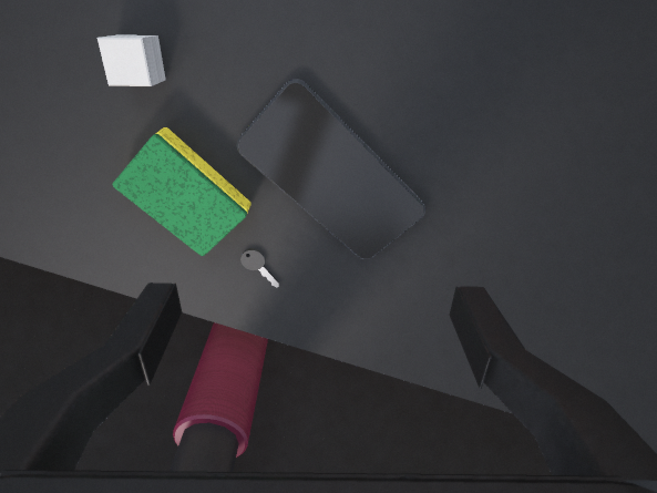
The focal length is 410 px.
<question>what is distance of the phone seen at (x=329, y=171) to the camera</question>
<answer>The scene depth at the phone seen at (x=329, y=171) is 32.2 centimeters.</answer>
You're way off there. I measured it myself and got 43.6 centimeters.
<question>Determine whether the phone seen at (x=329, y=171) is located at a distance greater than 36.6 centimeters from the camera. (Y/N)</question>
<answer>Y</answer>
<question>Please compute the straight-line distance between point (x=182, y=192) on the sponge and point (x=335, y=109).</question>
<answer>The distance from point (x=182, y=192) on the sponge to point (x=335, y=109) is 18.2 centimeters.</answer>
